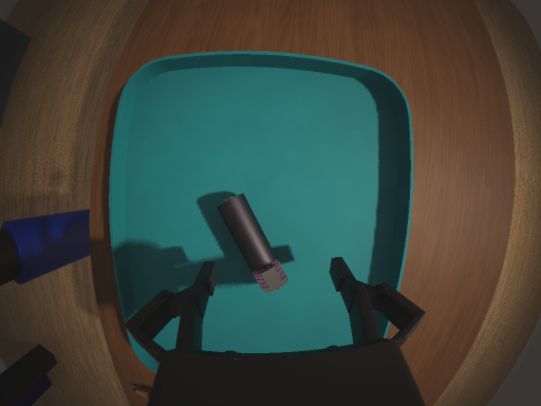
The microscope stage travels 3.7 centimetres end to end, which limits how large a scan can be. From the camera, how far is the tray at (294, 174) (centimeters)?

16

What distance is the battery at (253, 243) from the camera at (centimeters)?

14

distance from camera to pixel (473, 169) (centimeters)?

16.9

